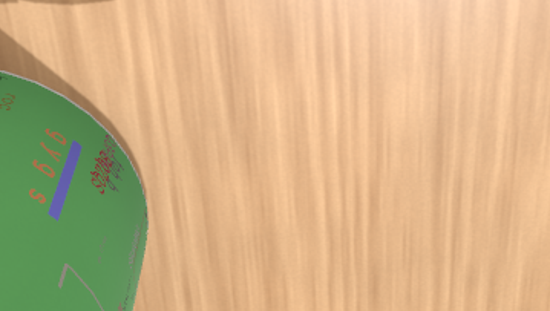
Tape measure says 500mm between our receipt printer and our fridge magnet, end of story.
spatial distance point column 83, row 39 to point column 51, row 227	49mm
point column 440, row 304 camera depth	262mm
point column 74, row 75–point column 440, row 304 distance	105mm
